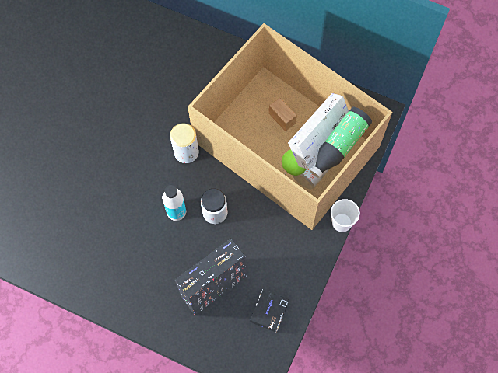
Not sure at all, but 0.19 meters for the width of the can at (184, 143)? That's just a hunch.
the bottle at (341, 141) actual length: 0.2 meters.
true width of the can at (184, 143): 0.06 meters.
